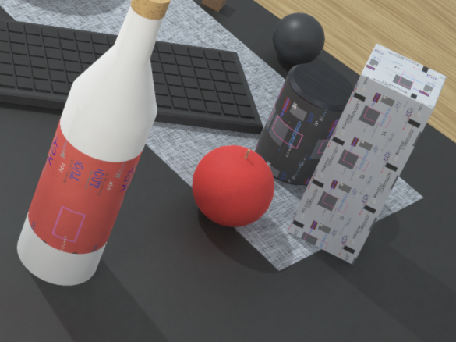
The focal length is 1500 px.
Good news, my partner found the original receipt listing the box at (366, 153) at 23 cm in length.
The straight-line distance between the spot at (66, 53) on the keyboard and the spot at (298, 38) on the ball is 30 cm.
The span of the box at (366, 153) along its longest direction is 23 cm.
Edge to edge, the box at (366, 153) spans 8 cm.
